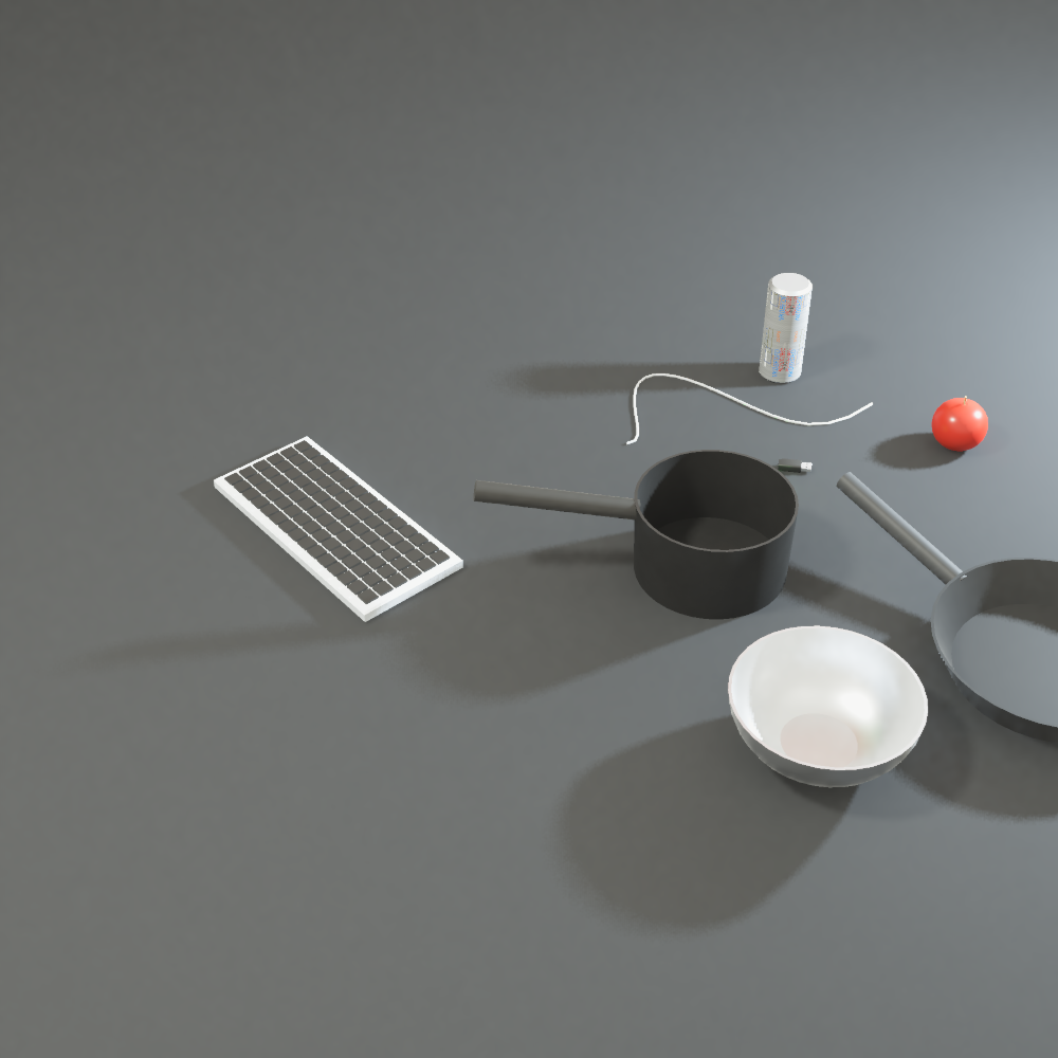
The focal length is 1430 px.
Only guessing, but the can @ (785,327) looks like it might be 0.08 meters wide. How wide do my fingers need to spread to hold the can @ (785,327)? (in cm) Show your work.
Distance from the camera ≈ 176.4 cm
Edges: (764, 325), (806, 331)
Size in pixels = √((806 - 764)² + (331 - 325)²) = 42 px
Physical size = distance from the camera · size in pixels / focal length = 176.4 · 42 / 1430 = 5.2 cm
